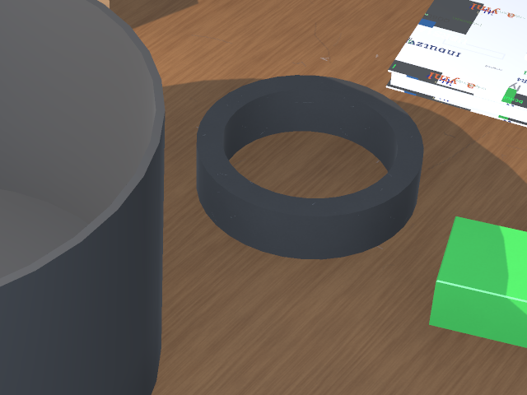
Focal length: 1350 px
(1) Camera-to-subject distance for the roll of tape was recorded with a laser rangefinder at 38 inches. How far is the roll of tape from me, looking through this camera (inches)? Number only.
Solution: 38
